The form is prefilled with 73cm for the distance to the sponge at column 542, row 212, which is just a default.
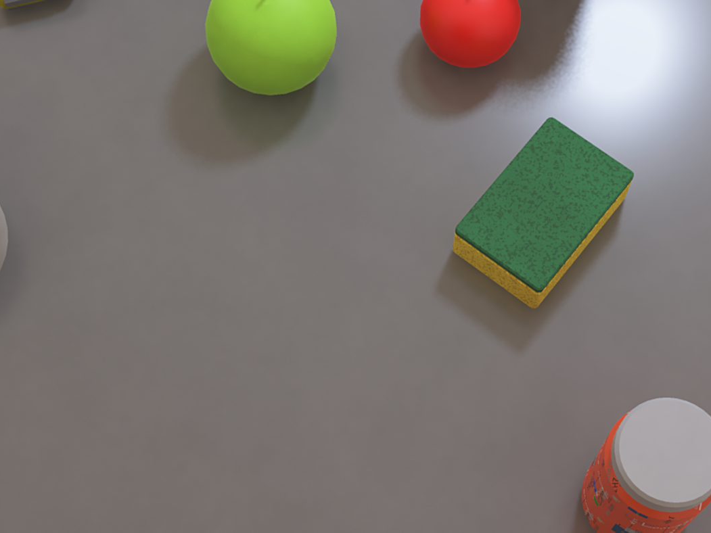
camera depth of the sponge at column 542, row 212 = 85cm
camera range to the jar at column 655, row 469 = 72cm
